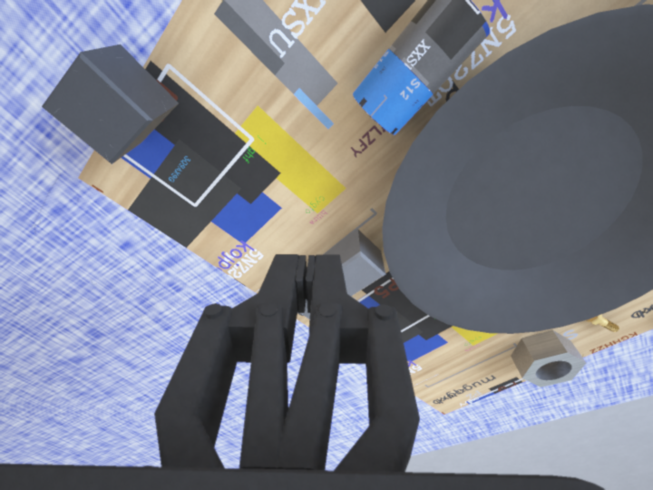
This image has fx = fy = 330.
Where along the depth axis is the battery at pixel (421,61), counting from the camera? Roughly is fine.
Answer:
0.12 metres
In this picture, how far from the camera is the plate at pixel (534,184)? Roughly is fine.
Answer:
0.18 metres
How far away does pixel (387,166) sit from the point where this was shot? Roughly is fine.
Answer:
0.18 metres
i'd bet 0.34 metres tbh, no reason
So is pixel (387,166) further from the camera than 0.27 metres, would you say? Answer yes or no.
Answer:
no
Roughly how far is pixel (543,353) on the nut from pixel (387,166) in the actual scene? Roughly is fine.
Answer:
0.18 metres
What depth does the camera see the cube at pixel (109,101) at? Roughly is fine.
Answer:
0.13 metres
